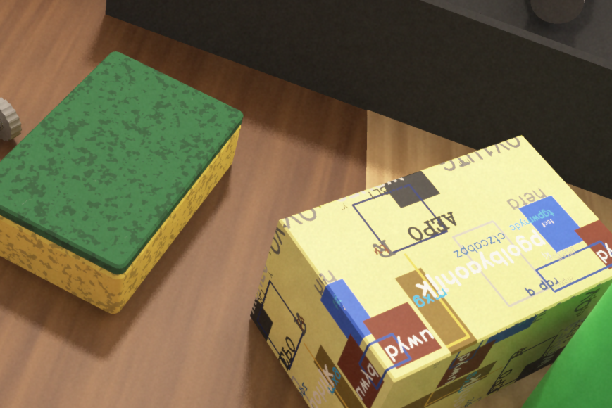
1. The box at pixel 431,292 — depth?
Roughly 37 cm.
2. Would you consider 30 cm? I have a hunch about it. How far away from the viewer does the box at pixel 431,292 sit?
Roughly 37 cm.
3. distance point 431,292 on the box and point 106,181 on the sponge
Roughly 14 cm.
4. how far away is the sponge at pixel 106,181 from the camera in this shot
Roughly 41 cm.
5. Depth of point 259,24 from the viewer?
Roughly 51 cm.
